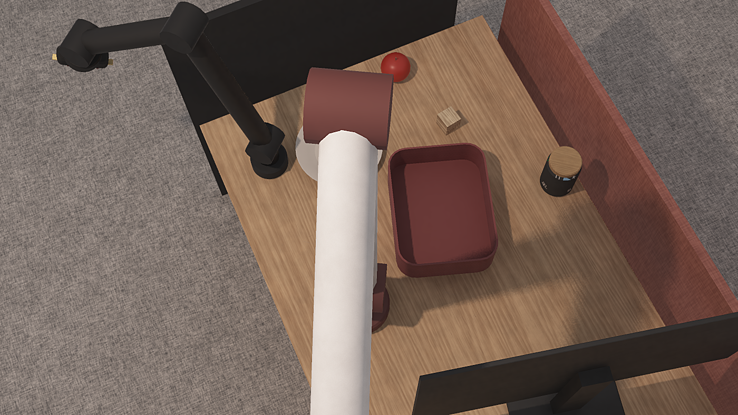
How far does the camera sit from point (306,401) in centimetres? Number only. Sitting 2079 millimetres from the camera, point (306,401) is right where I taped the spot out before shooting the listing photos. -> 207.9
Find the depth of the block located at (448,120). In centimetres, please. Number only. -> 167.3
